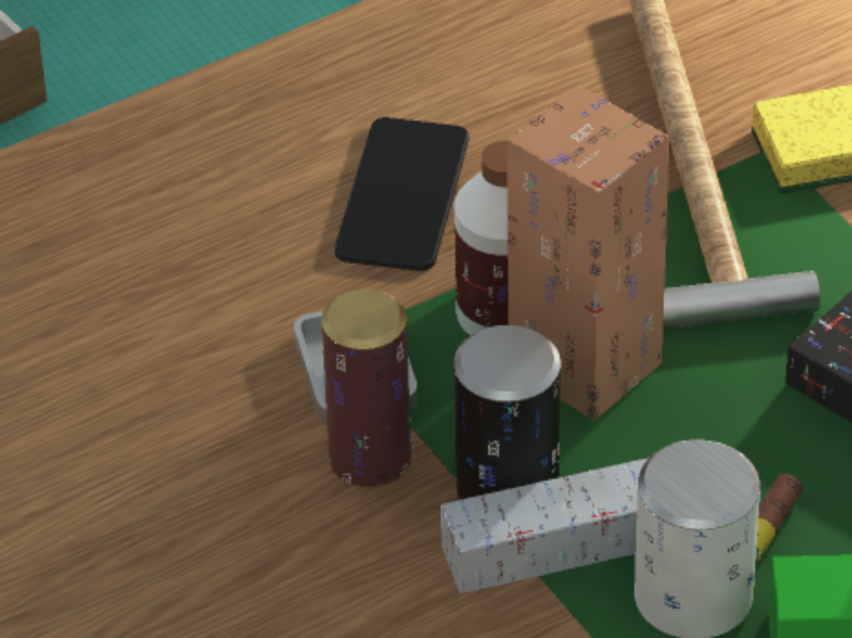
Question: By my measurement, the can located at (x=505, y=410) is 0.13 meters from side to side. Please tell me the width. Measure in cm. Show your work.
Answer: Real size ≈ 13.0 cm (your figure)
There's nothing to calculate: the width is 13.0 cm.
